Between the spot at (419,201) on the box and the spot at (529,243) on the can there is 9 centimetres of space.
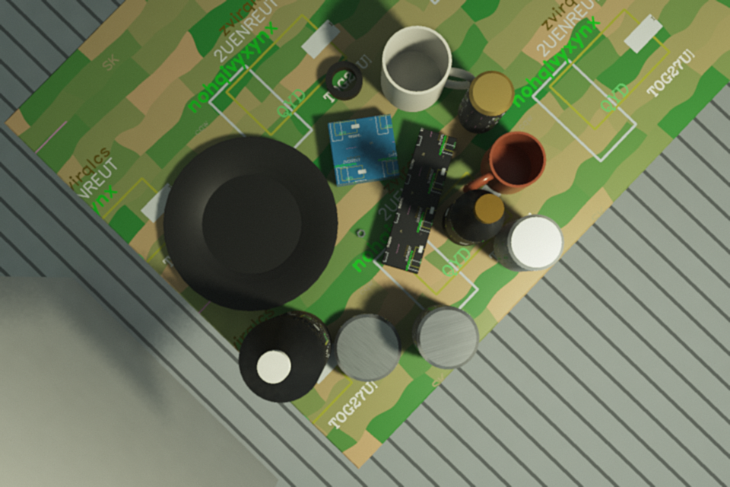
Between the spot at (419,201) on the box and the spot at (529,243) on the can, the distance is 9 centimetres.
